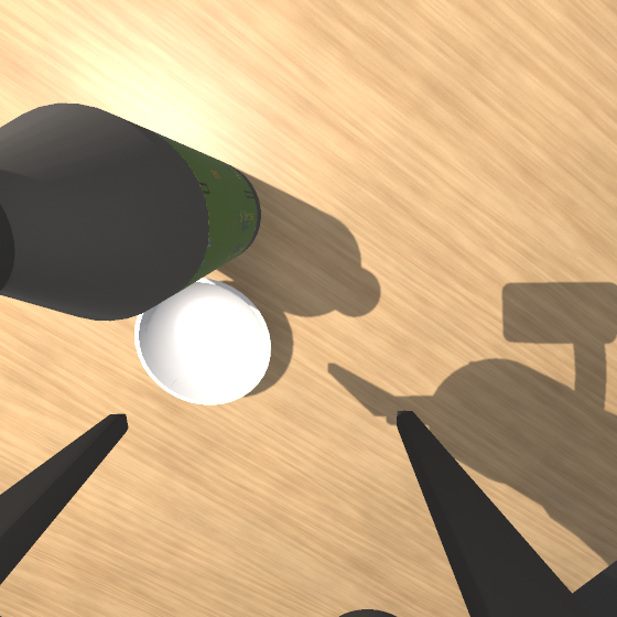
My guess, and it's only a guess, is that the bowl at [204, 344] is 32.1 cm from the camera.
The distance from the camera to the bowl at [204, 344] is 25.7 cm.
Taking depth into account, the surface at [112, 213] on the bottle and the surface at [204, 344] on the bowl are 18 cm apart.
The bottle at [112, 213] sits 8.6 cm from the camera.
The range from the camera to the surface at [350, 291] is 24.5 cm.
